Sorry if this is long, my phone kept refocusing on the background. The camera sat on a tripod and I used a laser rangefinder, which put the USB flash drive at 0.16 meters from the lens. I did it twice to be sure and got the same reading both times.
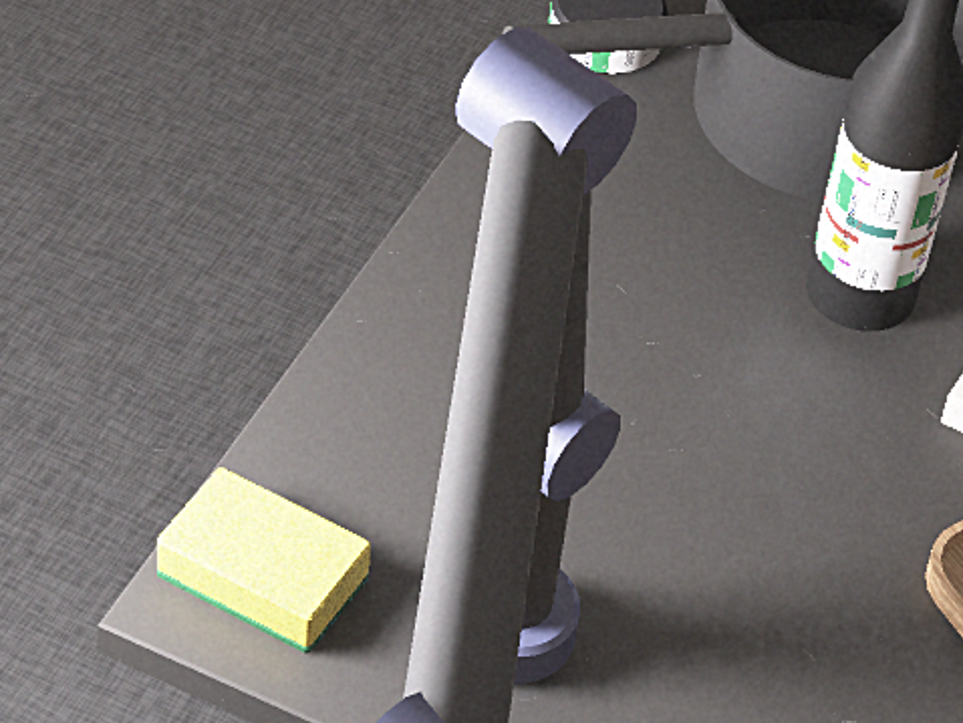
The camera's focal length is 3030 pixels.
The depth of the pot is 2.26 meters.
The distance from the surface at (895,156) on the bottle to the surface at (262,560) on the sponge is 0.48 meters.
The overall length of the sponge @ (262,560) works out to 0.12 meters.
